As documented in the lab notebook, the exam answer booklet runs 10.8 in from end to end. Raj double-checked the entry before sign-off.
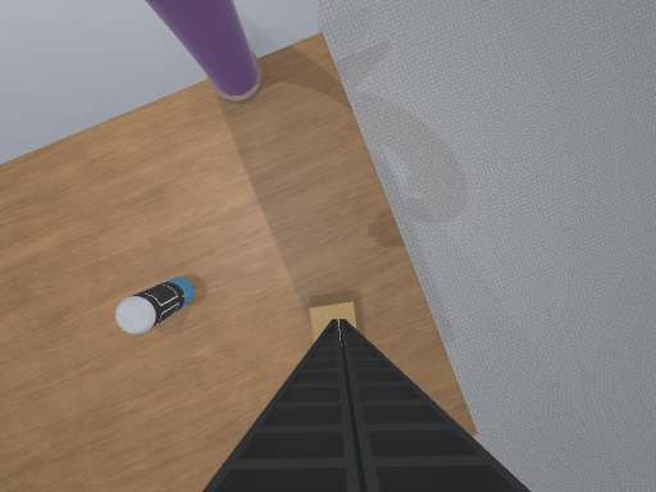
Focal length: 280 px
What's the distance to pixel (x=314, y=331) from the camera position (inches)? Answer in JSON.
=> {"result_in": 18}
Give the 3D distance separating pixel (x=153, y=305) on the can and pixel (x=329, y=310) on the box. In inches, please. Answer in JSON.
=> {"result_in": 10}
